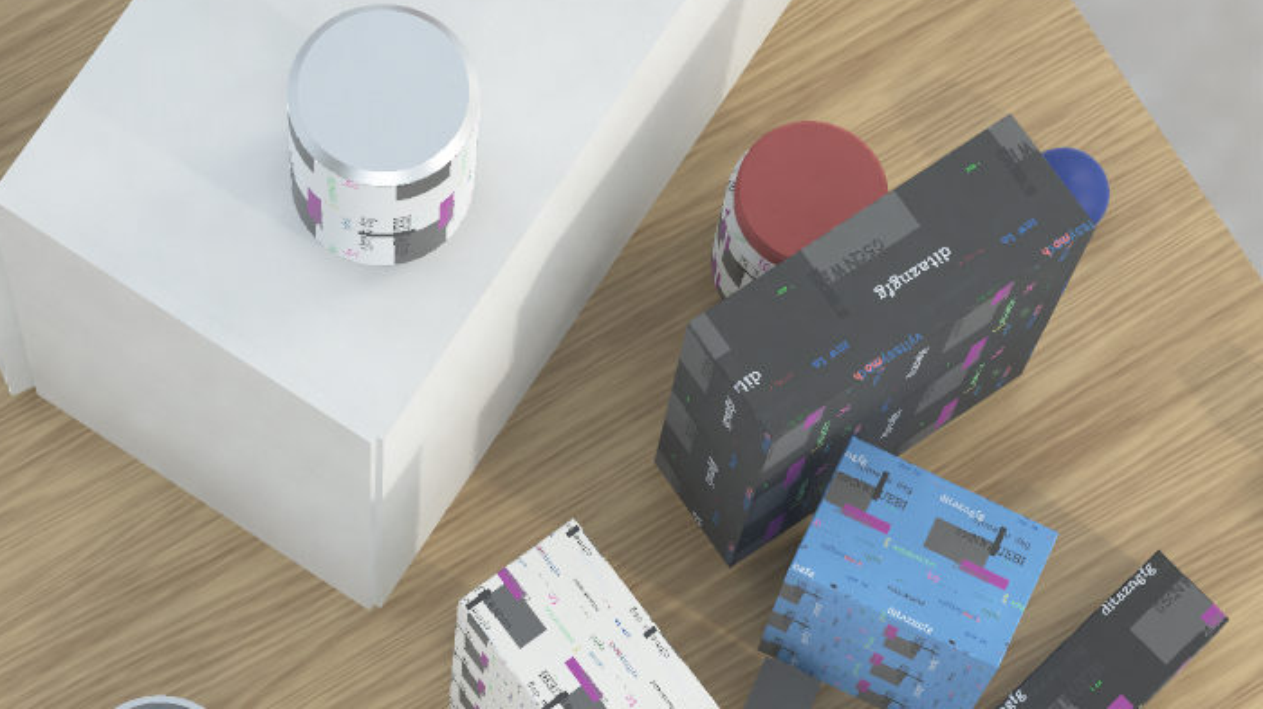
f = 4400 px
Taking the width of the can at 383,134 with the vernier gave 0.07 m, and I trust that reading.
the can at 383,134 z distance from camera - 1.64 m
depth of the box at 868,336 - 1.79 m
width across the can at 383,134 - 0.07 m
